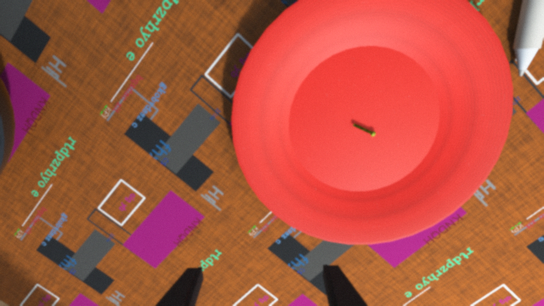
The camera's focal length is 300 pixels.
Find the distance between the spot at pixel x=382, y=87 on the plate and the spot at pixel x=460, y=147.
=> 3.3 inches
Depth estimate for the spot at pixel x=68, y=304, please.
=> 13.9 inches
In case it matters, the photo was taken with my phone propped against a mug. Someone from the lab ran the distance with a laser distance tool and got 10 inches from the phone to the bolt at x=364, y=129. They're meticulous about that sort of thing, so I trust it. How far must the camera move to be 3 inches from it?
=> 7 inches
